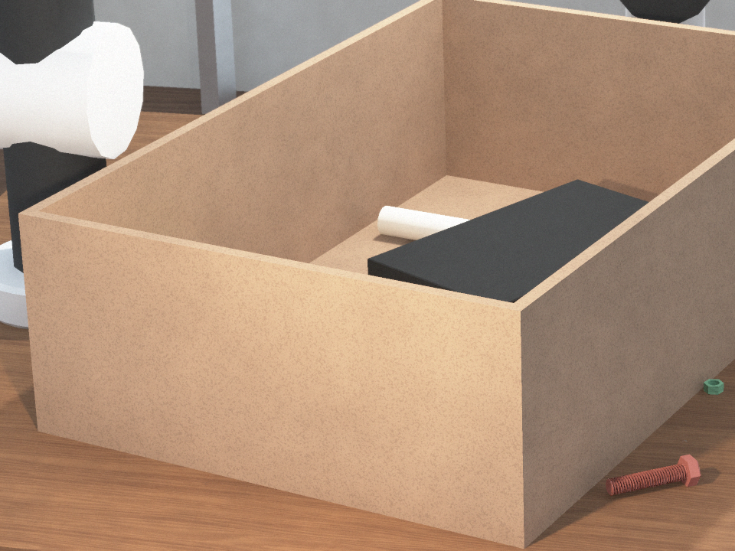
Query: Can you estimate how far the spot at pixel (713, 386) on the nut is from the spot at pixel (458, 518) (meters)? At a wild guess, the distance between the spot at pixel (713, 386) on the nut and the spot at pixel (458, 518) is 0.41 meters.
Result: Around 0.28 meters.
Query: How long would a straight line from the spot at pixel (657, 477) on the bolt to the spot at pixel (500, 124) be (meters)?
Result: Around 0.61 meters.
